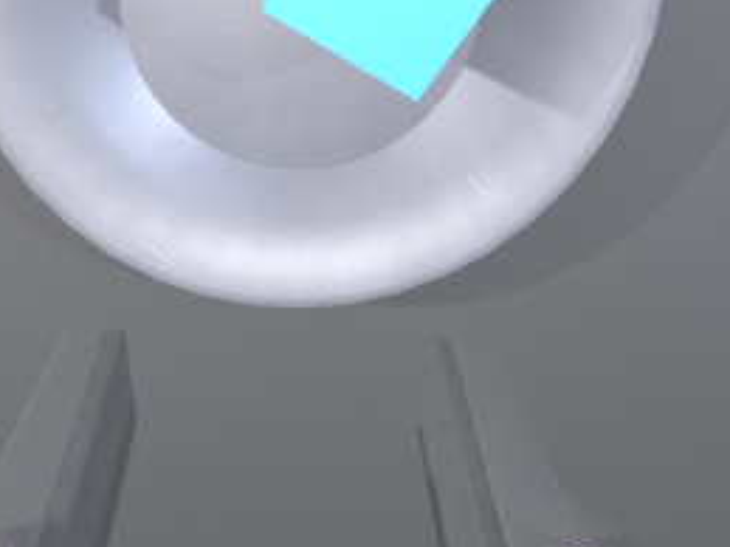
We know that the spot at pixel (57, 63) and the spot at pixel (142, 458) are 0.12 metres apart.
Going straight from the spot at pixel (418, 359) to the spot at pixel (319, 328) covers 0.028 metres.
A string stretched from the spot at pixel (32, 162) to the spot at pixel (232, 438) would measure 0.102 metres.
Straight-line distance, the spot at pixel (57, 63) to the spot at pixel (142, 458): 0.12 metres.
